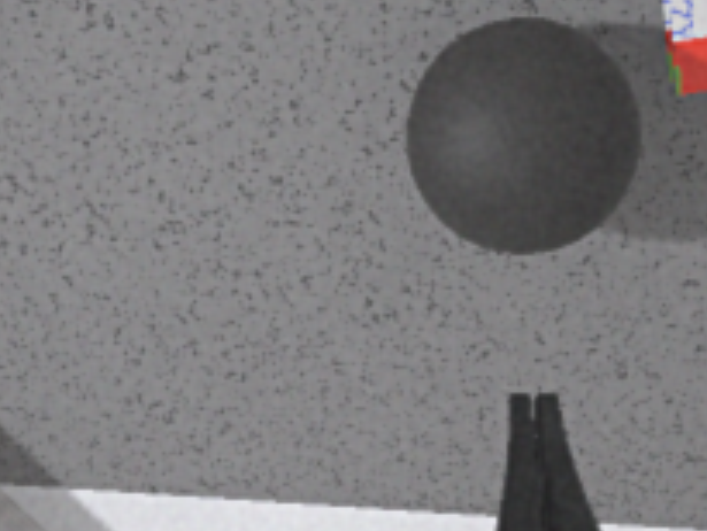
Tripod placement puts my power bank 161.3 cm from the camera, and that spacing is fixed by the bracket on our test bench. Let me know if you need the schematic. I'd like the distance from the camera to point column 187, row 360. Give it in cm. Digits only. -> 36.9
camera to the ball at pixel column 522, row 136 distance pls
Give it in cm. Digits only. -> 24.7
